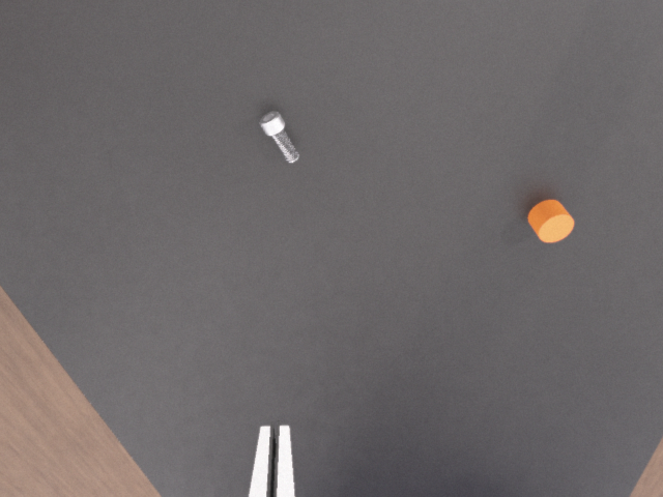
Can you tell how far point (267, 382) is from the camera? 587 millimeters.
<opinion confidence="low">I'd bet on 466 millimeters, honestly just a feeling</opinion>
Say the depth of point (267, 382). 587 millimeters.
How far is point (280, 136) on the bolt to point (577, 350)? 450 millimeters.
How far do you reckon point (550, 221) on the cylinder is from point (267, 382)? 329 millimeters.
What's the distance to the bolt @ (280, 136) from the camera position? 381 millimeters.
